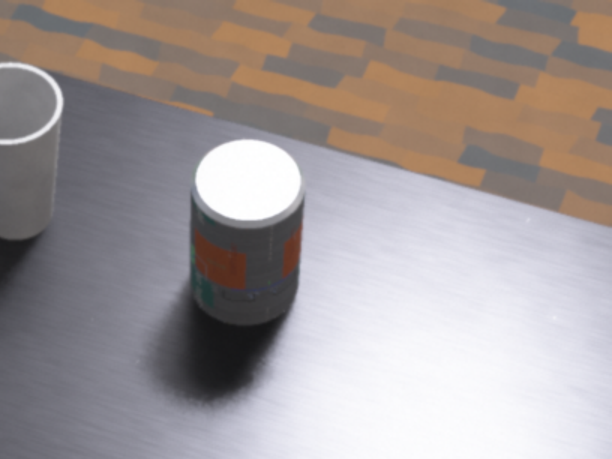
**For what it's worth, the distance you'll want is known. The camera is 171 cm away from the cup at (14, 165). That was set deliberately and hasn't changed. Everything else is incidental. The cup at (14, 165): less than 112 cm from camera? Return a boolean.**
false

